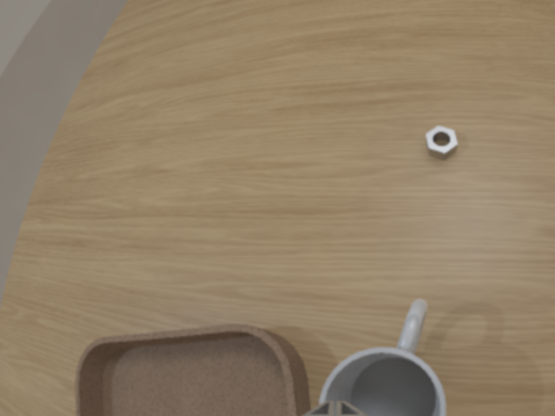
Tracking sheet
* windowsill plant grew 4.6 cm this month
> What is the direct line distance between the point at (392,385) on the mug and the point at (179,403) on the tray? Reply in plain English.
Around 19 cm, point to point.
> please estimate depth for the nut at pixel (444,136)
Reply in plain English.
31.7 cm.
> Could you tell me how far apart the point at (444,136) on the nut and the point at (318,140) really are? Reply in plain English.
My estimate is 12.1 cm.
